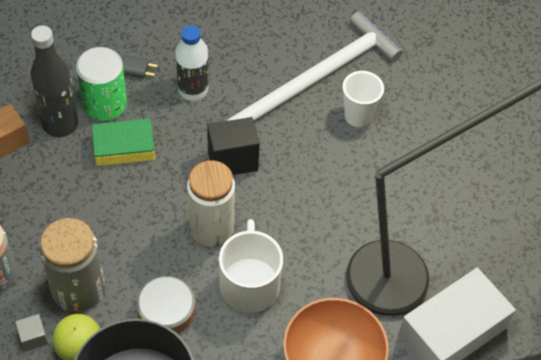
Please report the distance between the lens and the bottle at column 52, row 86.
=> Approximately 1.71 m.
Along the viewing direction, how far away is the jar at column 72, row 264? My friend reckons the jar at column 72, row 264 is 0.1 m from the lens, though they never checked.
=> The depth is 1.54 m.
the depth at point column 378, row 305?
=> Somewhere near 1.67 m.
